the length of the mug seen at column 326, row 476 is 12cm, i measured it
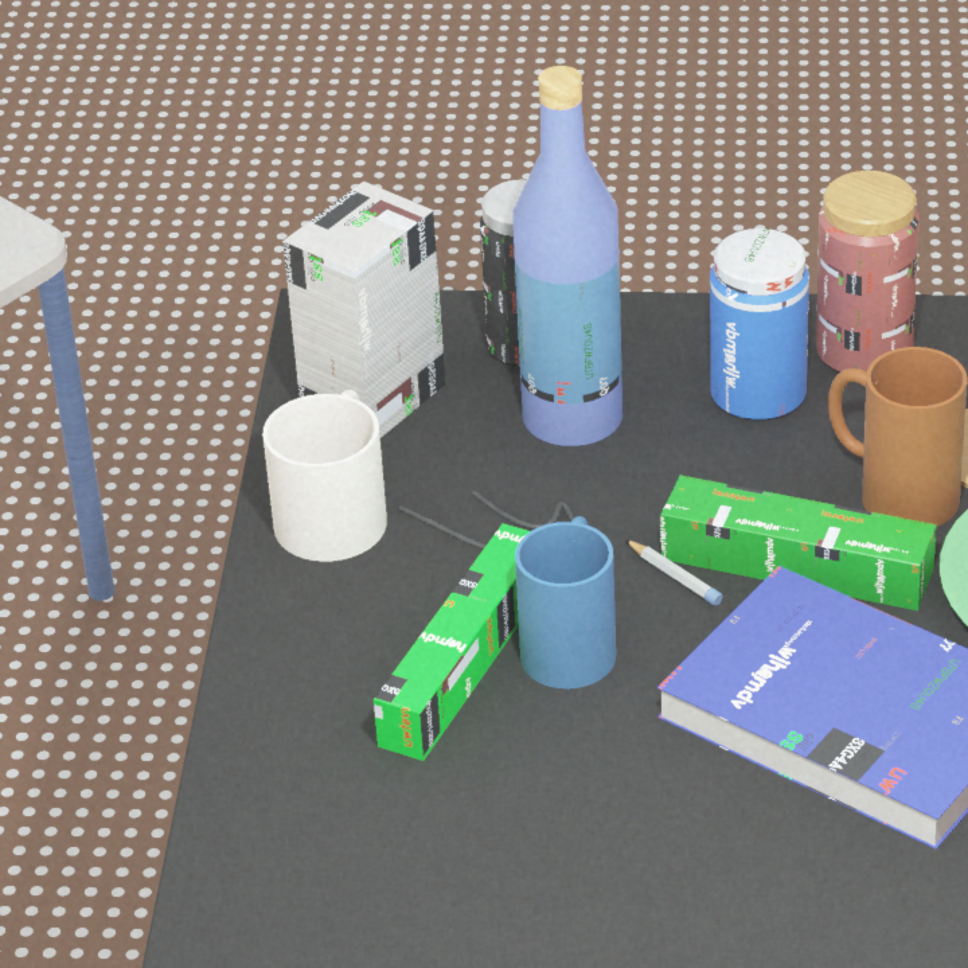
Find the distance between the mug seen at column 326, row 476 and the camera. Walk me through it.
Actual size ≈ 12.0 cm (given)
Edge pixels: (316, 395), (335, 559)
Size in the image = √((335 − 316)² + (559 − 395)²) = 165 px
Focal length ≈ 3300 px
Depth = focal length × actual size ÷ size in the image = 3300 × 12.0 ÷ 165 = 240.0 cm
